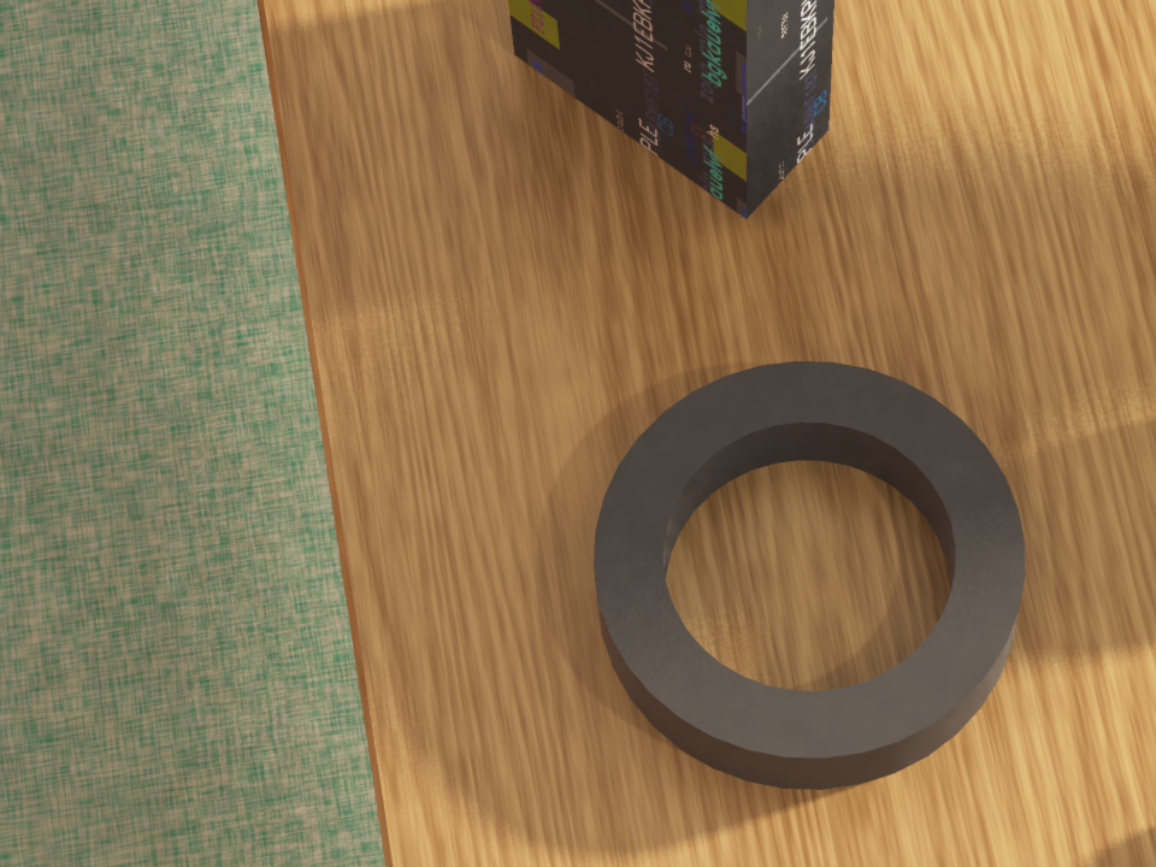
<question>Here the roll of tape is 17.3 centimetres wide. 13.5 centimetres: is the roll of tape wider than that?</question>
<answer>yes</answer>
